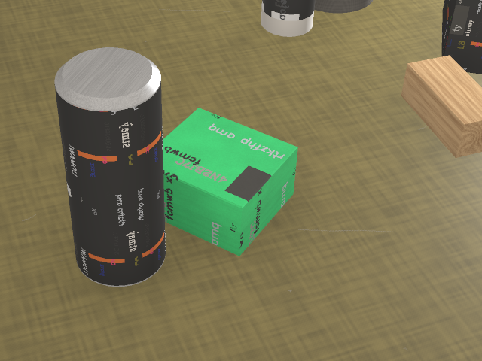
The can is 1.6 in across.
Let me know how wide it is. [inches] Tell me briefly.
1.6 in wide.
